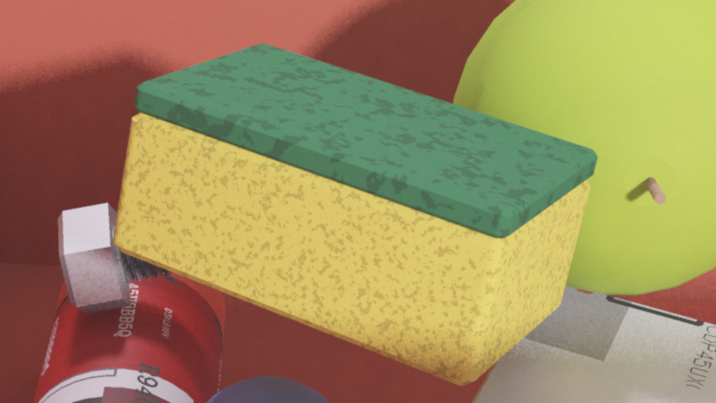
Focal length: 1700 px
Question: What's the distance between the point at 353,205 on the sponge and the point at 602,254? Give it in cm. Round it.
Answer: 7 cm.

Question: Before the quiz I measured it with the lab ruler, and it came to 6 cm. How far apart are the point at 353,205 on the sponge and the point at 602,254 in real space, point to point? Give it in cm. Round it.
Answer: 6 cm.

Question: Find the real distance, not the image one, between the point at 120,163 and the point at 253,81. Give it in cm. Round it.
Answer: 13 cm.

